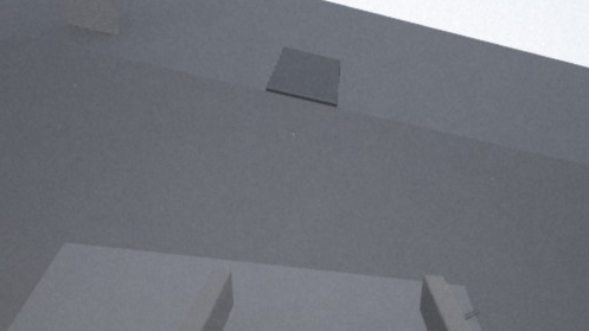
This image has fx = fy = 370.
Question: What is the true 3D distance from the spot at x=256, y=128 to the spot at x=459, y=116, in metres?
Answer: That's roughly 2.35 m.

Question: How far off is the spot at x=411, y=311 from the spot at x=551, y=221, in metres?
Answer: They're about 0.251 m apart.

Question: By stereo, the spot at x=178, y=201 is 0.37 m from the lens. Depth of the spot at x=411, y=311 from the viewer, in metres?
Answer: It's 0.309 m away.

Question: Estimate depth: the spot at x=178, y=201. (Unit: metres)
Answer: Depth: 0.37 m.

